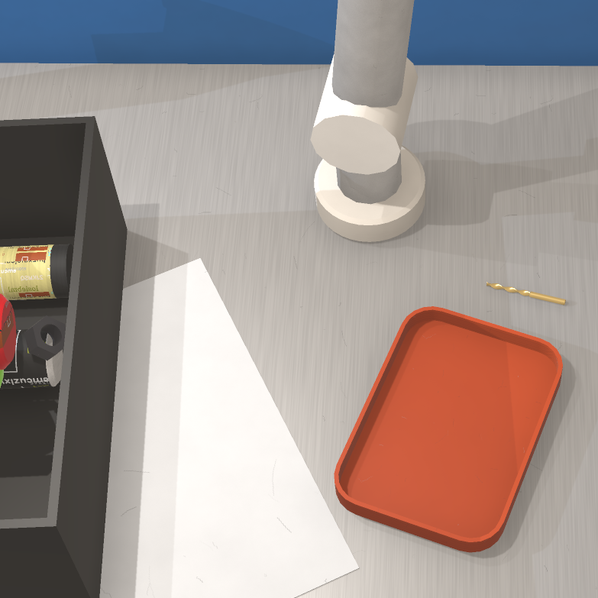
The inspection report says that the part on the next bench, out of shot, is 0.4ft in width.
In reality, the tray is 0.5ft wide.
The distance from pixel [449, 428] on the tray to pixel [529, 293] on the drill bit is 0.5ft.
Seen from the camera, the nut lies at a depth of 4.5ft.
